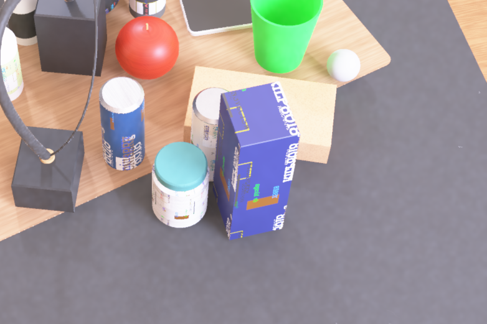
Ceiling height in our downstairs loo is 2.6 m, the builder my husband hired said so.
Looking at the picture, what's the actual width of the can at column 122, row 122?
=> Somewhere near 0.05 m.
